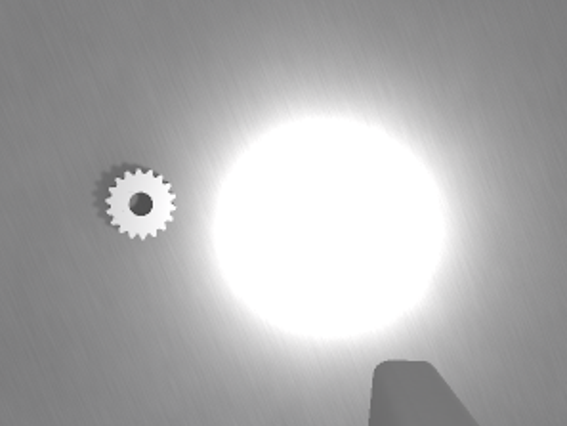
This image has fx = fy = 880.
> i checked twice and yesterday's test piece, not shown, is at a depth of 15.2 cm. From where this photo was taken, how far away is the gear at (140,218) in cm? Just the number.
33.9
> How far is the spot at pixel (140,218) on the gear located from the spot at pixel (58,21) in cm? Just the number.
8.6
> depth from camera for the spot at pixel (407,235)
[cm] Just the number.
37.7
